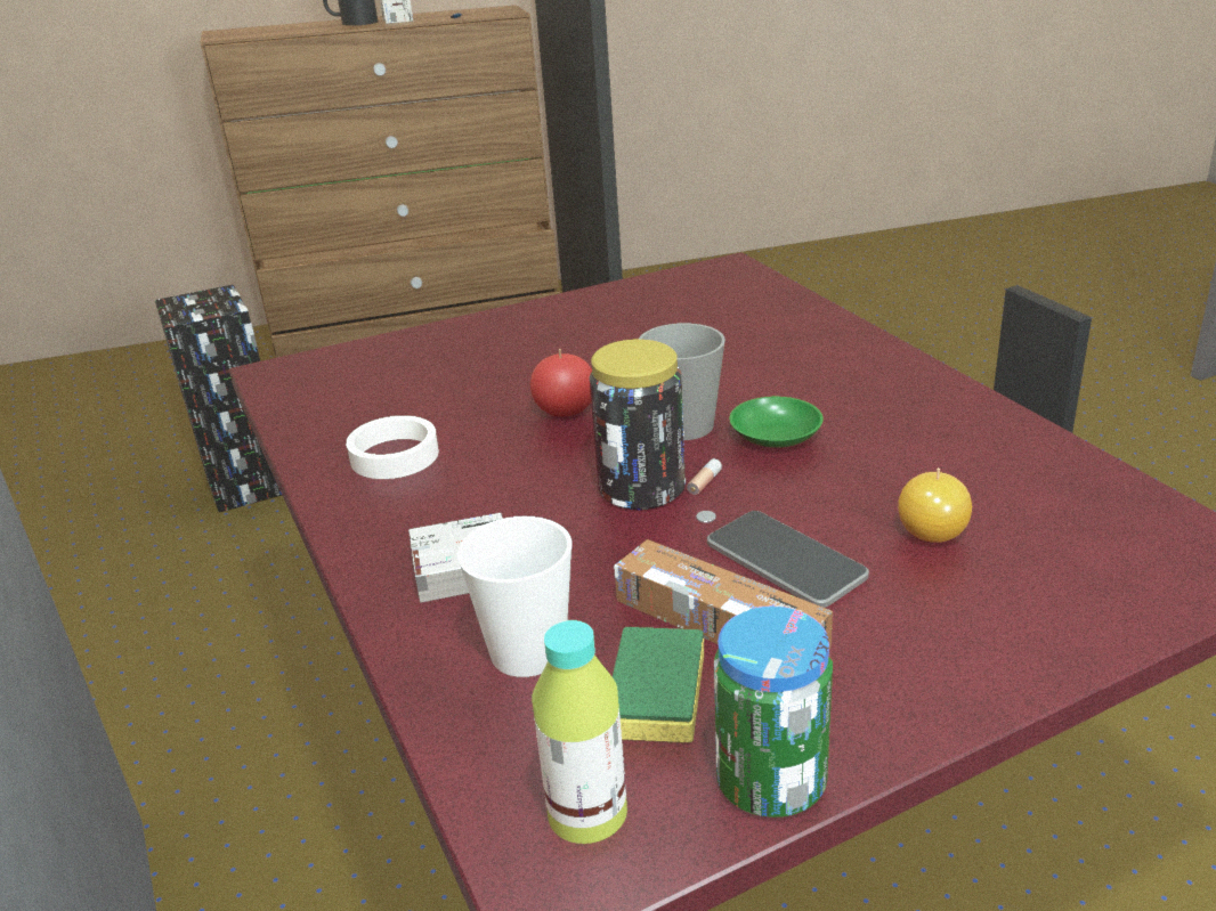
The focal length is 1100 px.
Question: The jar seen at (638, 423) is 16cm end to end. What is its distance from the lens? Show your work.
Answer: Physical size = 16.0 cm (given)
Endpoints: (634, 340), (640, 508)
Apparent size = sqrt((640 - 634)**2 + (508 - 340)**2) = 168 px
Distance from the camera = focal length * physical size / apparent size = 1100 * 16.0 / 168 = 104.8 cm
